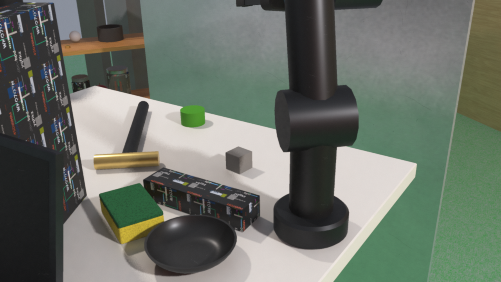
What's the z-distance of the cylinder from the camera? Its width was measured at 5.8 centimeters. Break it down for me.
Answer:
Actual size ≈ 5.8 cm, as given
Edges: (180, 117), (204, 115)
Size in the image = √((204 - 180)² + (117 - 115)²) = 24 px
Focal length ≈ 500 px
Distance from the camera = focal length × actual size / size in the image = 500 × 5.8 / 24 = 120.8 cm
